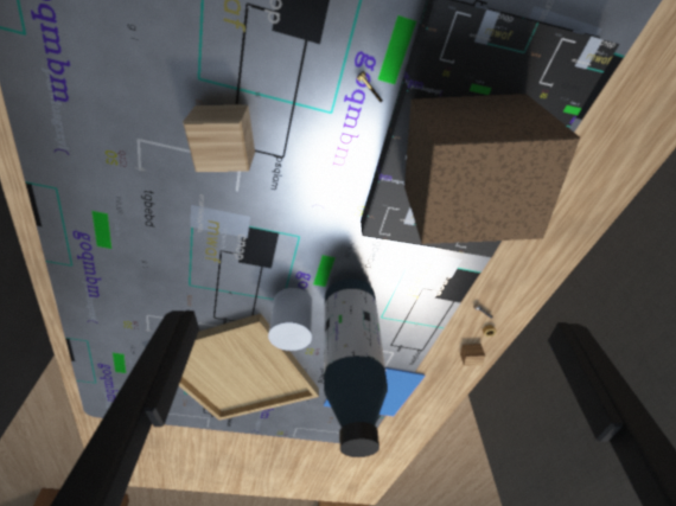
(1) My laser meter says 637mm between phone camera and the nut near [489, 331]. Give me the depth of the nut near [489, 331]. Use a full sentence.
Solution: The distance from the camera to the nut near [489, 331] is 637mm.
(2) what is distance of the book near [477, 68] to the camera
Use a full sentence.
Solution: The book near [477, 68] has a depth from the camera of 353mm.
